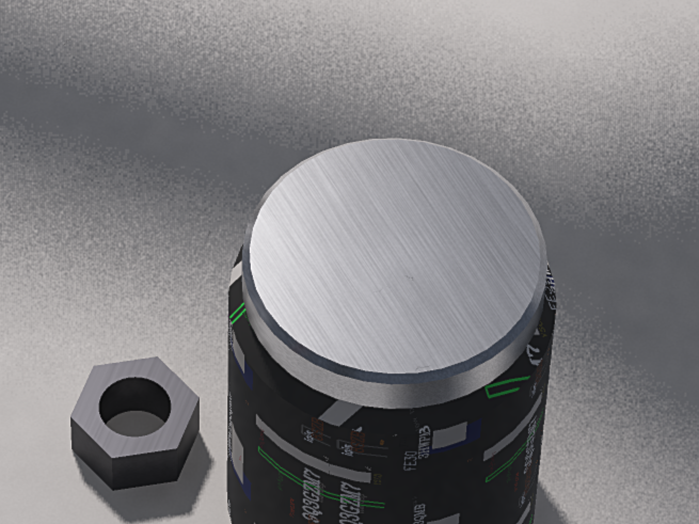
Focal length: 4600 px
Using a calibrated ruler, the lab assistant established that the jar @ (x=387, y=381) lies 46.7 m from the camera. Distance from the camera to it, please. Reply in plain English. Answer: Roughly 46.7 inches. The 46.7 m figure must have the wrong number or unit.
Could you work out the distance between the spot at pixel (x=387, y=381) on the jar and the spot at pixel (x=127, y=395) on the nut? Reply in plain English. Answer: Around 5.8 inches.
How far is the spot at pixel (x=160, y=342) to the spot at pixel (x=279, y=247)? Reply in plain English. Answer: Approximately 5.3 inches.
